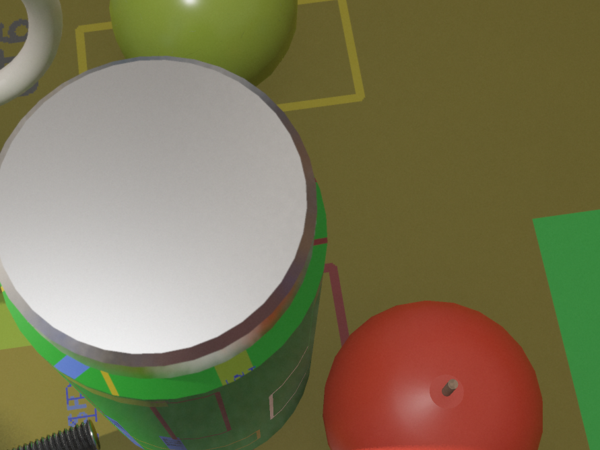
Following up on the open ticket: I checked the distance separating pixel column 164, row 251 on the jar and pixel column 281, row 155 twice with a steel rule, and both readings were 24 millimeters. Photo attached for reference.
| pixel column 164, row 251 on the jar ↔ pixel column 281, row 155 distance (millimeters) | 24 |
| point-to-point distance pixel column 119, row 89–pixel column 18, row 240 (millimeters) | 29 |
